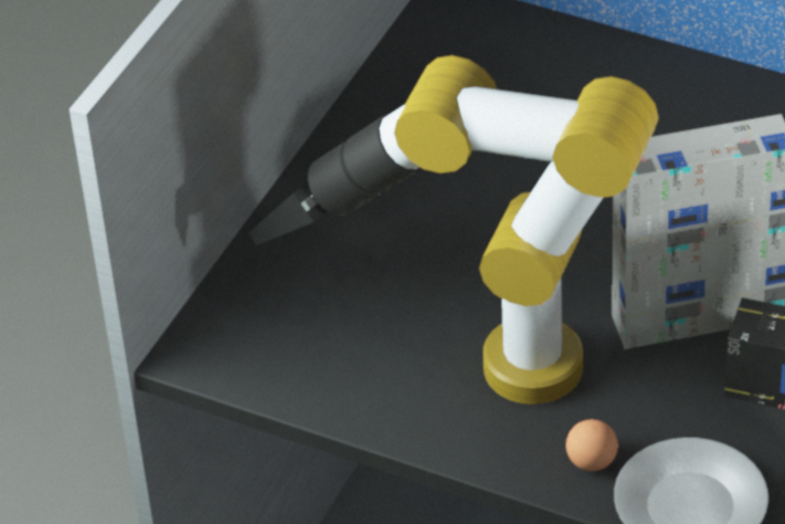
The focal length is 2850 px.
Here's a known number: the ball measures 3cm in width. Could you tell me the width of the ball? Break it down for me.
Real size ≈ 3.0 cm (your figure)
There's nothing to calculate: the width is 3.0 cm.
